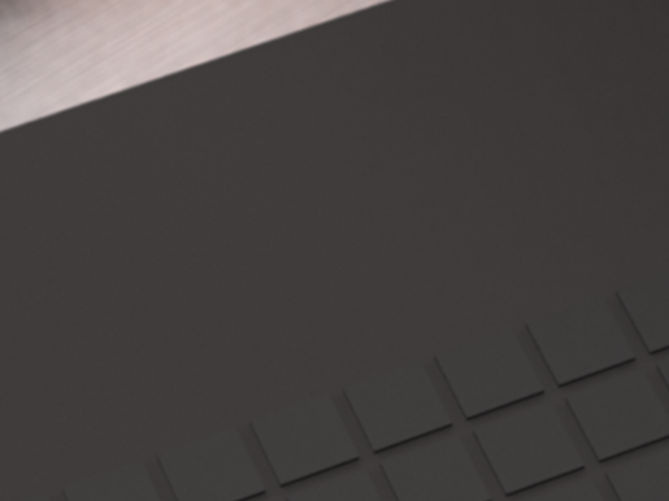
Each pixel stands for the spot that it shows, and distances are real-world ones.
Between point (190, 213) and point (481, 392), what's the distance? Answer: 7.3 cm
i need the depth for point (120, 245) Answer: 88.4 cm
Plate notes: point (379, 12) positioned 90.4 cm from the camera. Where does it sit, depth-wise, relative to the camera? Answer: 90.4 cm
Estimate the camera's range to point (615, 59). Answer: 89.4 cm
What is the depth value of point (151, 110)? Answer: 89.2 cm
